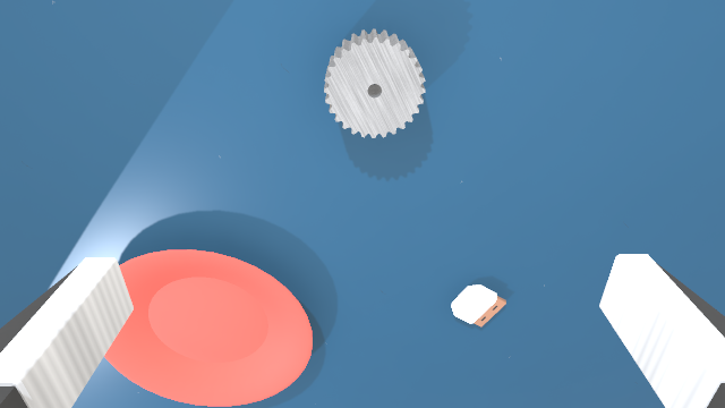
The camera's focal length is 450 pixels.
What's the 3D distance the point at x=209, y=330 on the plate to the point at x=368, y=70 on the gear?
22.2 centimeters
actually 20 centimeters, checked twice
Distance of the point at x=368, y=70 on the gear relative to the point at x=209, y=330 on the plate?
20 centimeters
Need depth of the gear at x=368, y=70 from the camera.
19.2 centimeters
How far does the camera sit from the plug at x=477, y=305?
27.9 centimeters
